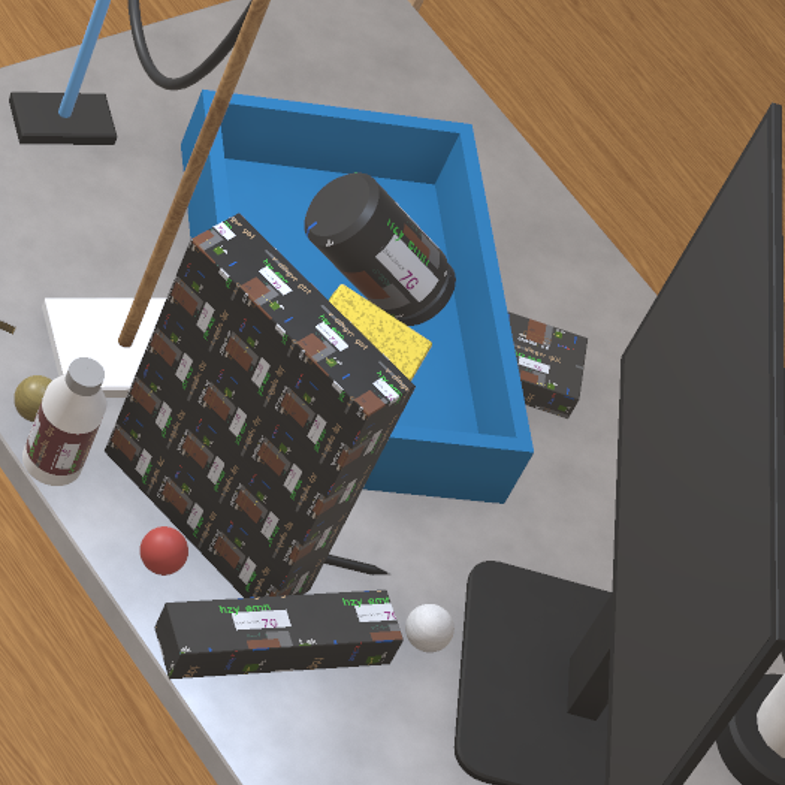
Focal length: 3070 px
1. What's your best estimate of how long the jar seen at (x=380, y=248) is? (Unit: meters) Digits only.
0.15
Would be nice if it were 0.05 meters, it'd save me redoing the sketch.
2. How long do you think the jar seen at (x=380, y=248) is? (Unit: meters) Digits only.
0.15
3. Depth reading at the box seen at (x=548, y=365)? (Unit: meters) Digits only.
2.73
